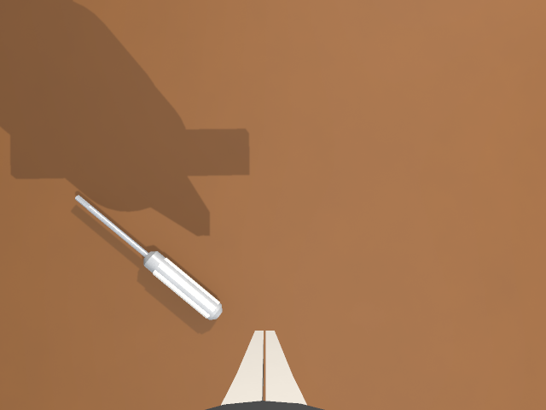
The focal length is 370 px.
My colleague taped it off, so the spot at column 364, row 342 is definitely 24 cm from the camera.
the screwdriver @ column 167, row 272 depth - 22 cm
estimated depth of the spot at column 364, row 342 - 24 cm
